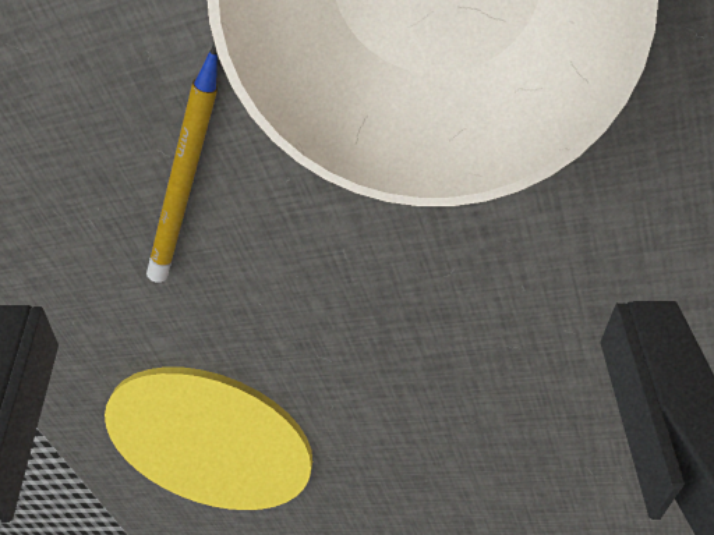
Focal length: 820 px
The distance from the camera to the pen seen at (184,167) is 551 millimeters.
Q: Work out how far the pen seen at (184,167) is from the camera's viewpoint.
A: 551 millimeters
